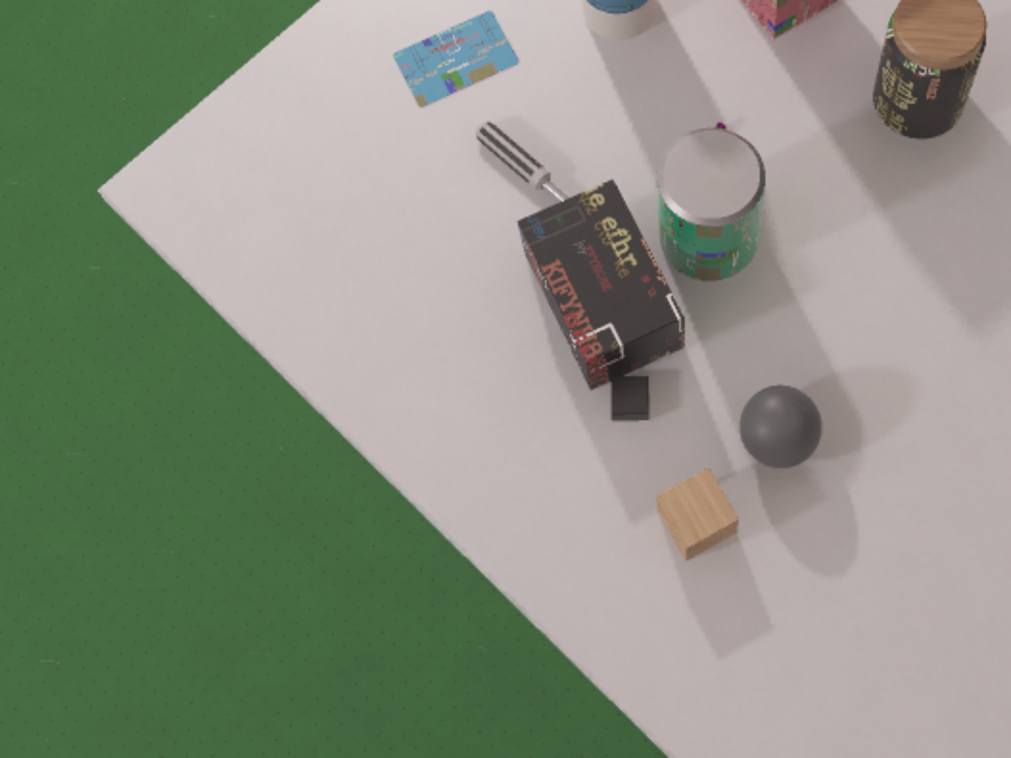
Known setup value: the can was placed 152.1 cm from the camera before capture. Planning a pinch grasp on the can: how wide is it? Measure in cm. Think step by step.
Distance from the camera = 152.1 cm (as stated)
Edge pixels: (658, 205), (762, 205)
Size in the image = 762 - 658 = 104 px
Focal length ≈ 1620 px
Real size = distance from the camera * size in the image / focal length = 152.1 * 104 / 1620 = 9.8 cm
